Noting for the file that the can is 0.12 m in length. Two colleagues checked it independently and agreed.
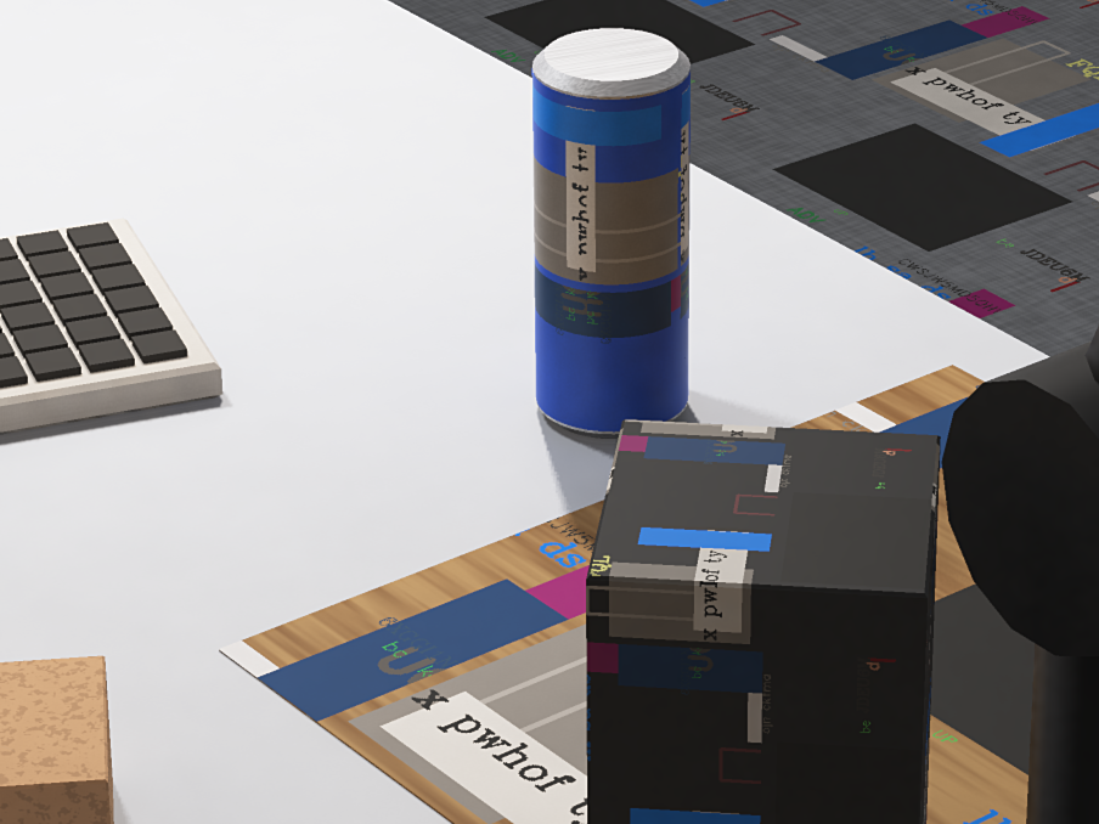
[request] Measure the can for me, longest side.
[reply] 0.12 m
